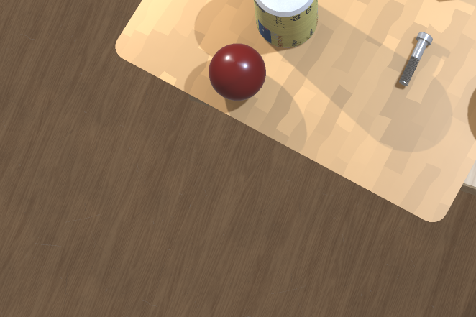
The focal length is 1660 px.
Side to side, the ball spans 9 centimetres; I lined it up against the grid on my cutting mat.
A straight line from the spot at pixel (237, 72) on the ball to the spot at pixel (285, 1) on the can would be 14 centimetres long.
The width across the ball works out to 9 centimetres.
